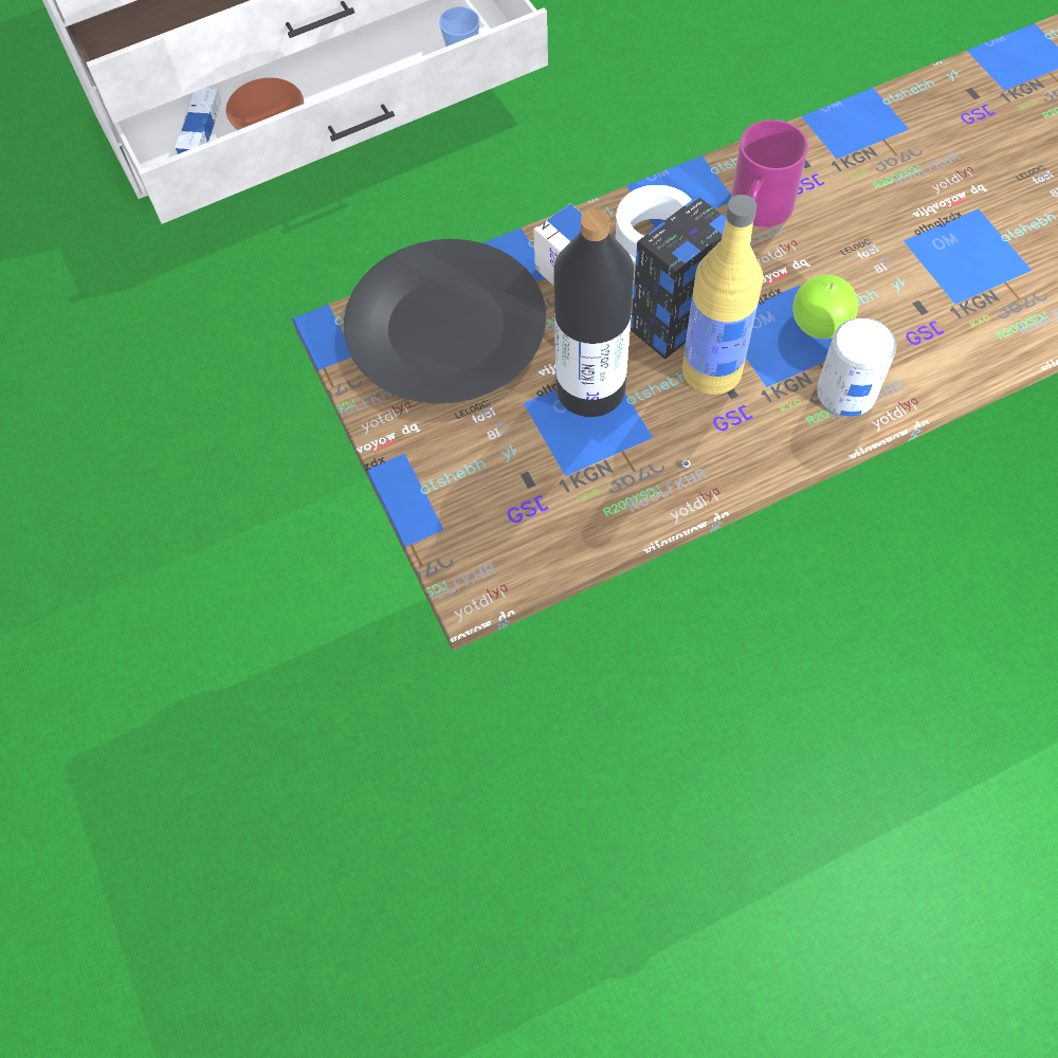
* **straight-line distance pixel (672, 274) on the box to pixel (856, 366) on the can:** 24 cm
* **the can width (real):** 7 cm
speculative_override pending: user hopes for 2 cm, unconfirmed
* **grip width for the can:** 7 cm
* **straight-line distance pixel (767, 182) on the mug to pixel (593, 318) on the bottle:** 40 cm
